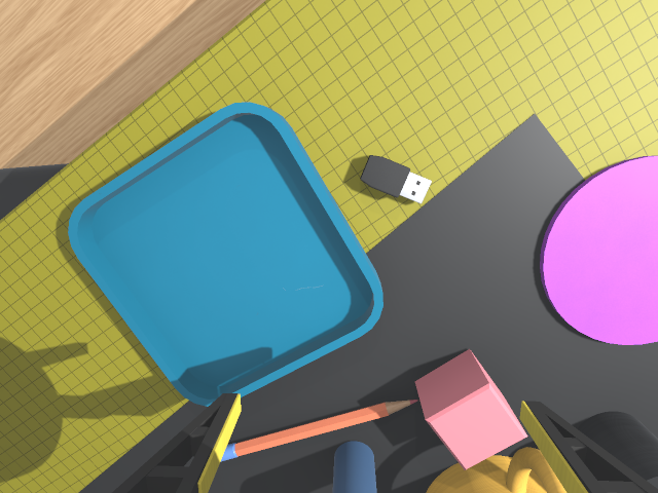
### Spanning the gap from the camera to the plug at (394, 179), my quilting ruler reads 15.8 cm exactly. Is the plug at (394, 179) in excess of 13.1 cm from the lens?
yes

